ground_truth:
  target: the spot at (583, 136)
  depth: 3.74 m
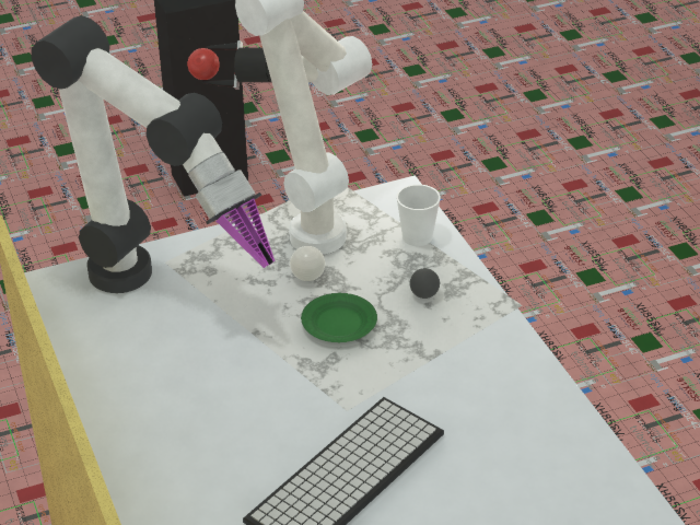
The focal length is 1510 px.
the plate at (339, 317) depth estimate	2.24 m
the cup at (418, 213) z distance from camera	2.32 m
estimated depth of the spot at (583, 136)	3.74 m
